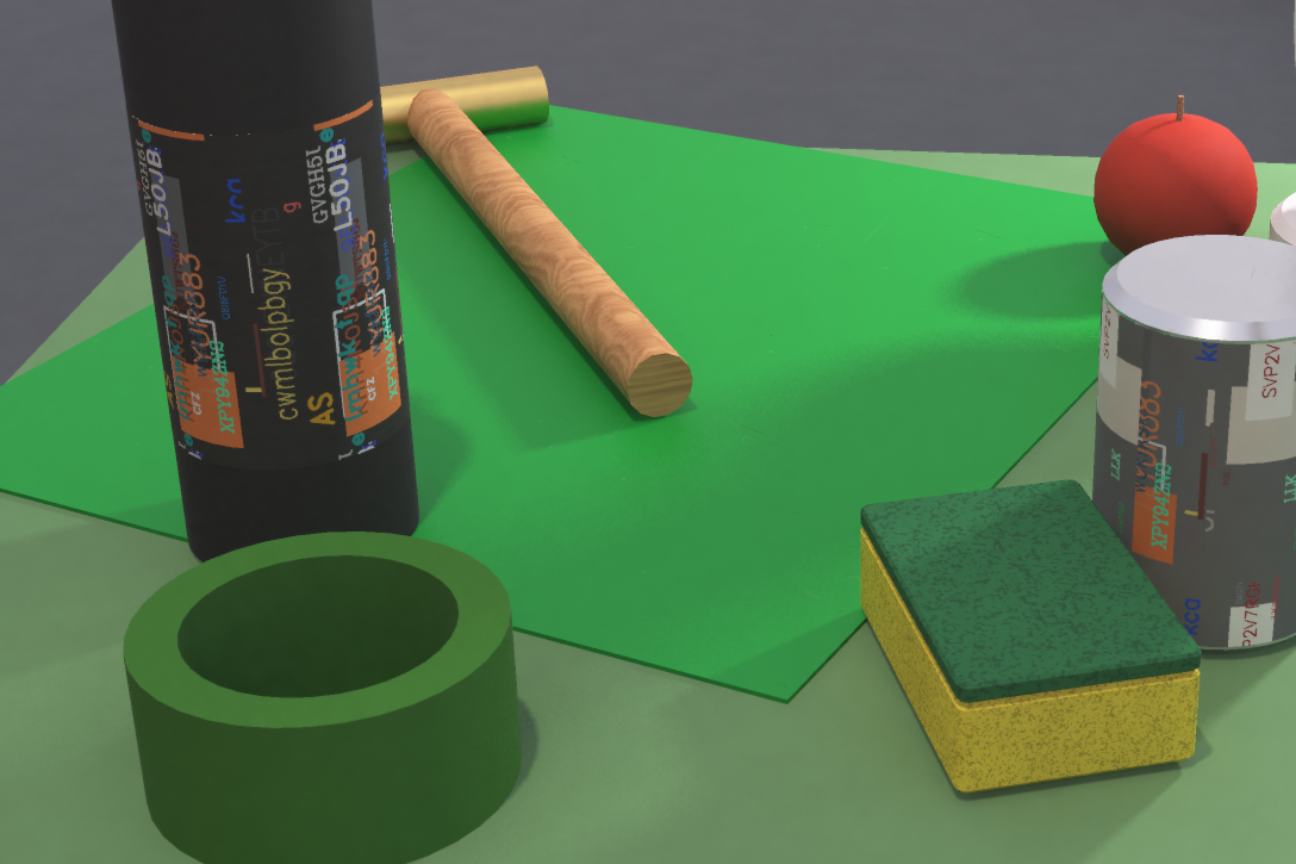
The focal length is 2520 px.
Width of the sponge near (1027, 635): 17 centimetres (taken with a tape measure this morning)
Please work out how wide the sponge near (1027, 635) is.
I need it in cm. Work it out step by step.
Actual span ≈ 17.0 cm (from the question)
No estimate is needed, so the answer is 17.0 cm.
